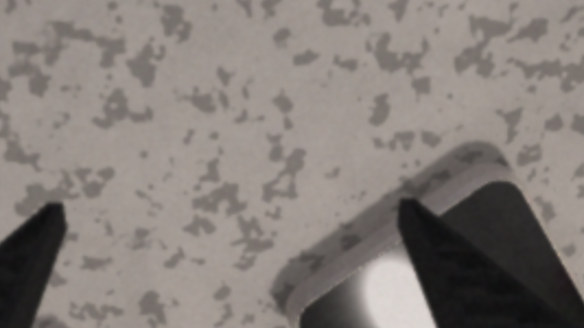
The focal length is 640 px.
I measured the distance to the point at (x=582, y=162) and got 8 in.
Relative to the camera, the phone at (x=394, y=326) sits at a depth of 8 in.
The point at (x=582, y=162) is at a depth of 8 in.
